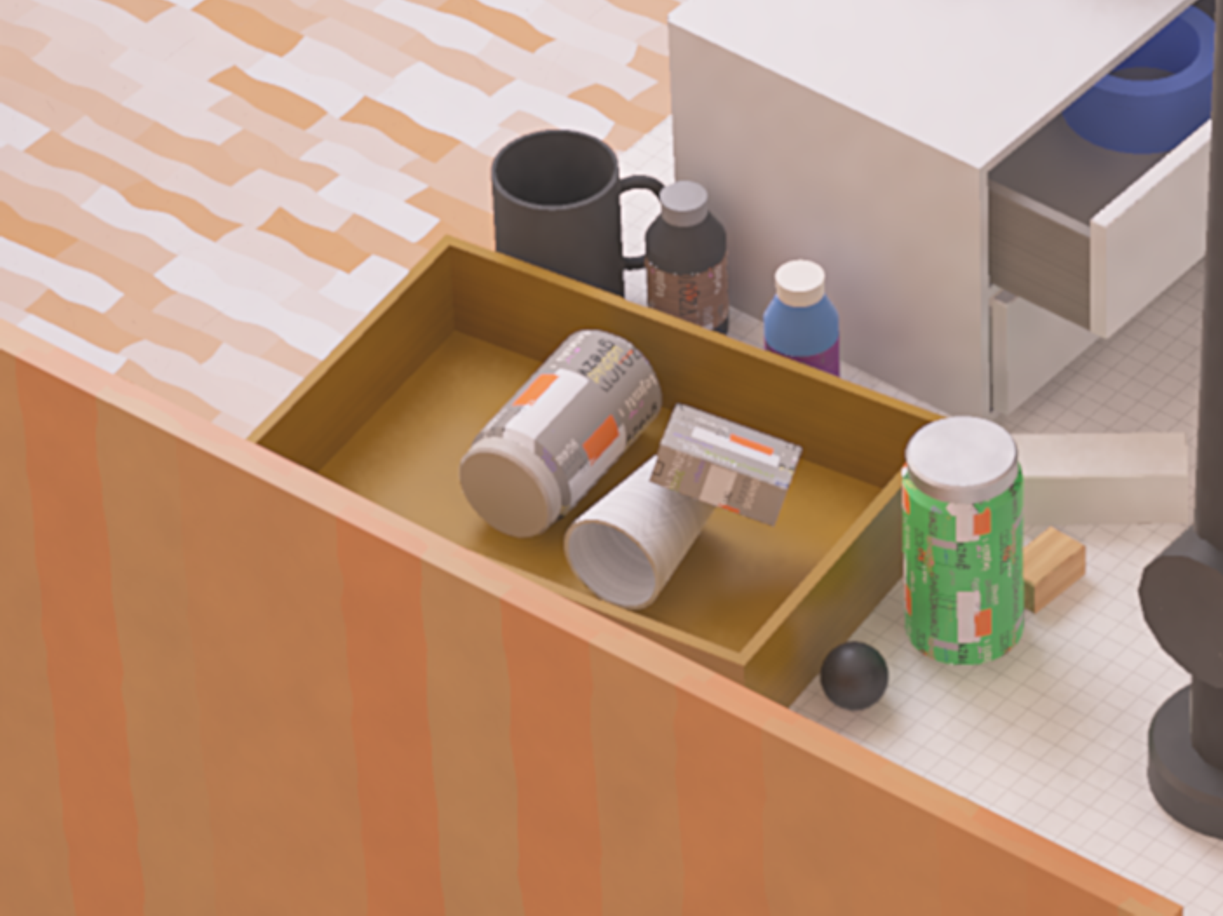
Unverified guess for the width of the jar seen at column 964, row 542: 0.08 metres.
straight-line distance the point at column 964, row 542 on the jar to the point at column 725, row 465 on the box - 0.17 metres
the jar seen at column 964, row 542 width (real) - 0.07 metres
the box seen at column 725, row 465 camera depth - 5.09 metres
